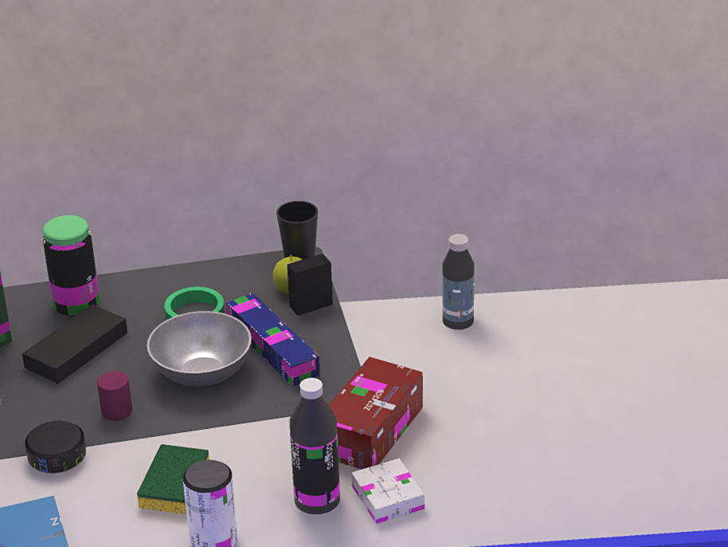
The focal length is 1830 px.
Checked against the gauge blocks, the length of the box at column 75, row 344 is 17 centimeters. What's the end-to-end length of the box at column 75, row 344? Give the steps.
Actual size = 17.0 cm, as given
There's nothing to calculate: the length is 17.0 cm.
